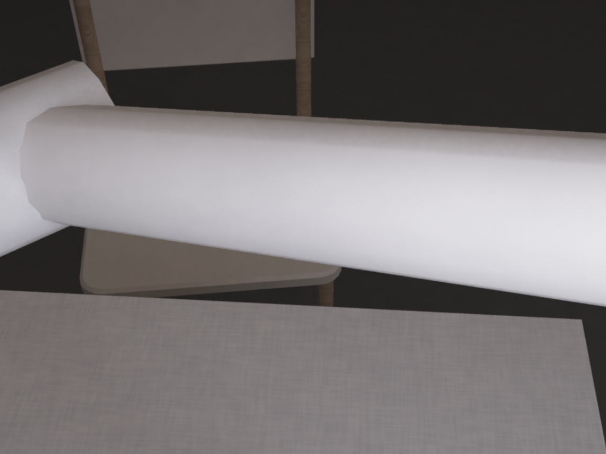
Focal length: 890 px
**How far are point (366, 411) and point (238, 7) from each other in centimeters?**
About 89.2 cm.

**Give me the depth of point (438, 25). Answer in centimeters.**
285.9 cm.

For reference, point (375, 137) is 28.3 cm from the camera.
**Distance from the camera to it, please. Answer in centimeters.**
28.3 cm.

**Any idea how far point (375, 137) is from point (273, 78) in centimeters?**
I get 220.9 cm.

